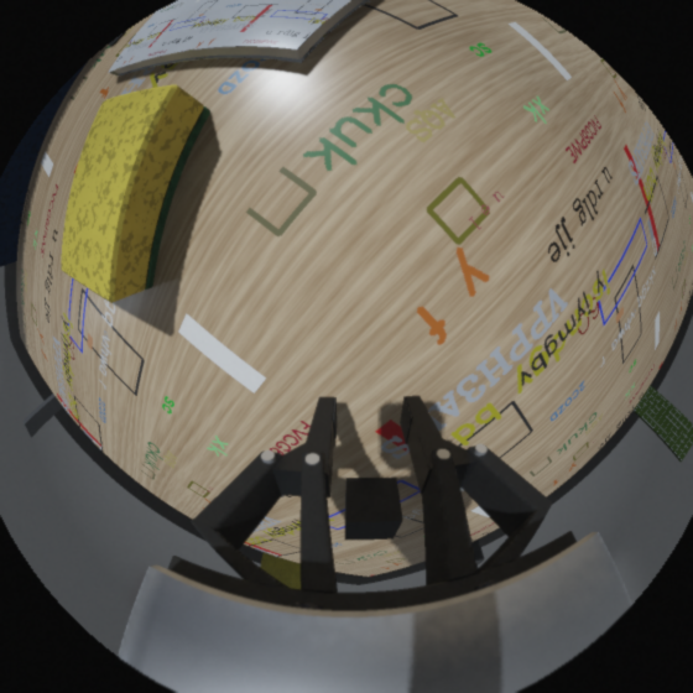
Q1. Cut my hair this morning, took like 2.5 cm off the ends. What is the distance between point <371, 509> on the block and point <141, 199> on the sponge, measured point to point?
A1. Around 21.1 cm, point to point.

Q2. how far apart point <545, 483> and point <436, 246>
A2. Around 30.3 cm.

